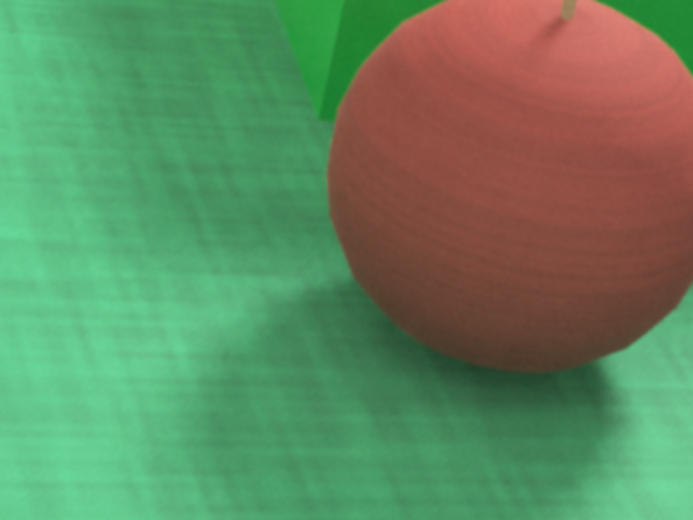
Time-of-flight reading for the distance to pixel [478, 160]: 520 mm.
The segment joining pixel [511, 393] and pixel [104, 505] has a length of 90 mm.
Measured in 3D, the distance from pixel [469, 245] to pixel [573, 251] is 18 mm.
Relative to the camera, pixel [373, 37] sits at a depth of 626 mm.
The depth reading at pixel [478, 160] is 520 mm.
